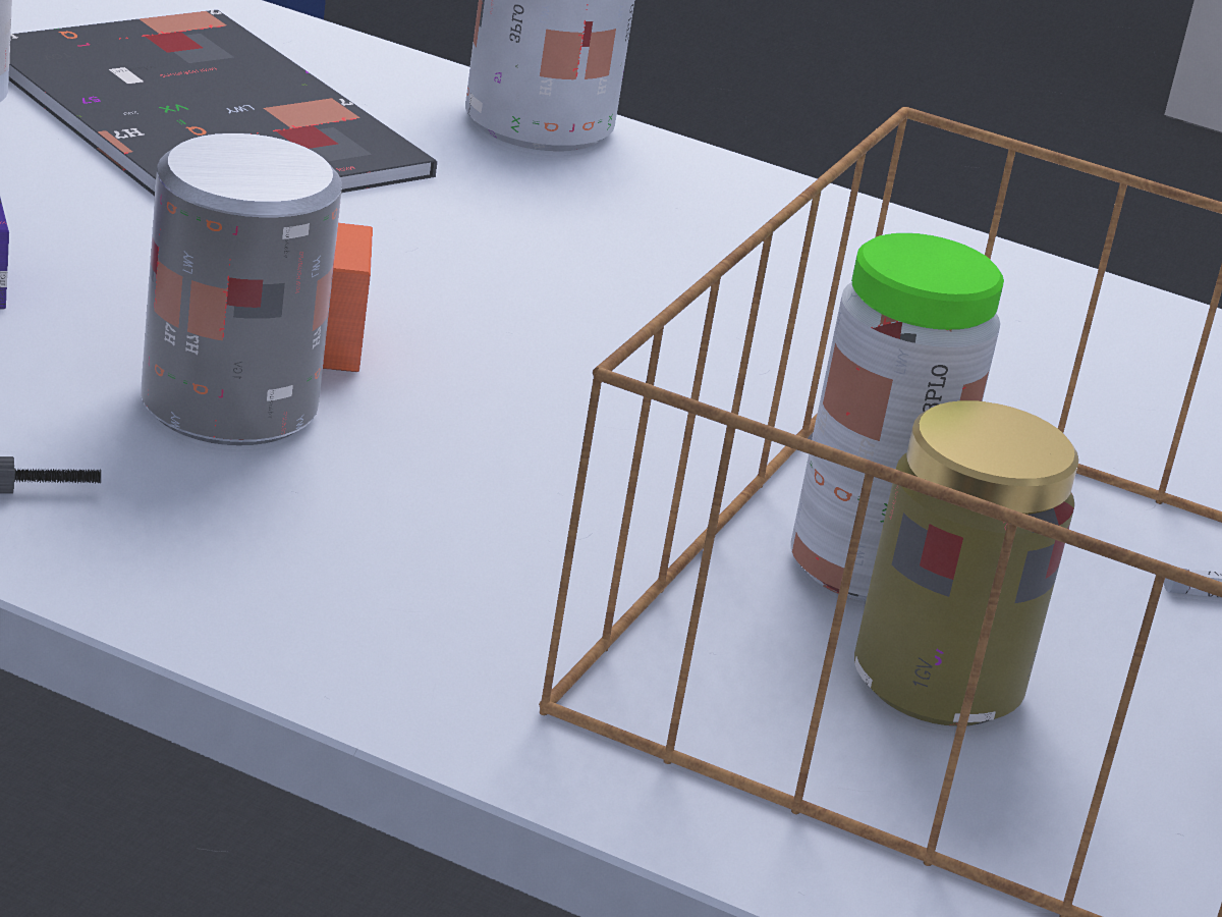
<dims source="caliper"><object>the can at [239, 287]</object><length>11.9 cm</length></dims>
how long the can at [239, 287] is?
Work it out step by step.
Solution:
Real span = 11.9 cm (given)
No estimate is needed, so the answer is 11.9 cm.
